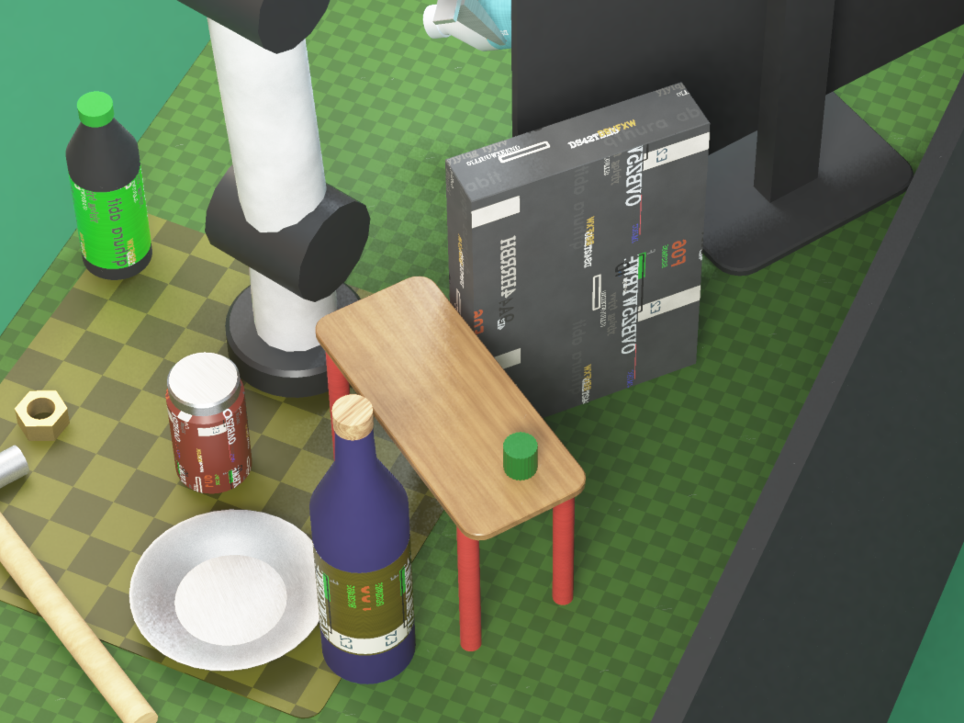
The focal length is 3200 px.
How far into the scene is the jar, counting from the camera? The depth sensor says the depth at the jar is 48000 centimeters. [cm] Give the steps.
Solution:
48000 centimeters can't be right, so I'll go by the picture.
Actual size ≈ 6.4 cm
Edge pixels: (170, 427), (247, 418)
Size in the image = √((247 − 170)² + (427 − 418)²) = 78 px
Distance from the camera = focal length × actual size / size in the image = 3200 × 6.4 / 78 = 262.6 cm
